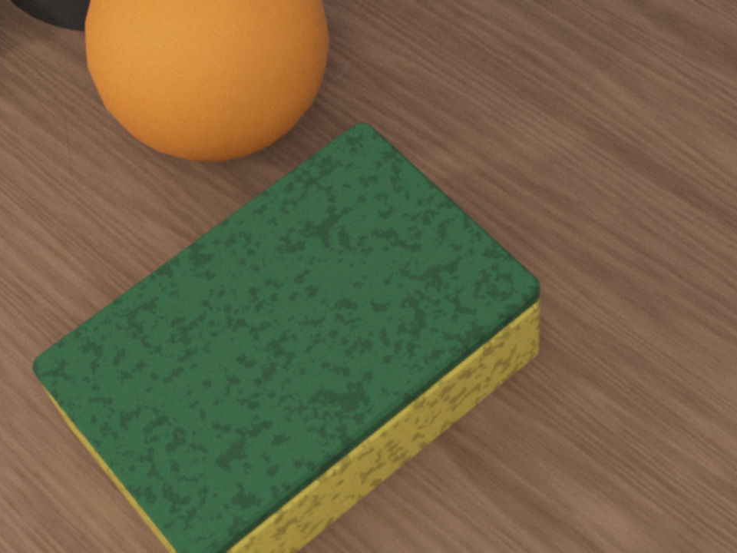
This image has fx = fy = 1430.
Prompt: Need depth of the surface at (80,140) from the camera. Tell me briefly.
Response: 0.423 m or so.

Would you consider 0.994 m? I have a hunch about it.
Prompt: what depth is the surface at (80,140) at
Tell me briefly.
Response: 0.423 m.

